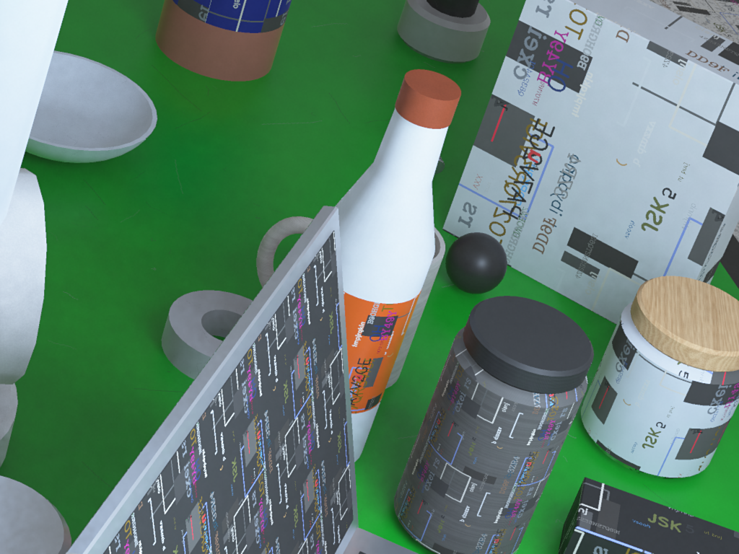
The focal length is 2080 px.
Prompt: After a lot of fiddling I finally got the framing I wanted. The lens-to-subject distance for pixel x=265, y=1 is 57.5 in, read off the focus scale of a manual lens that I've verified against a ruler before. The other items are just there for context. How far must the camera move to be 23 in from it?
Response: 34.5 in.

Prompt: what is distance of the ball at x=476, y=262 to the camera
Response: ~51.9 in.

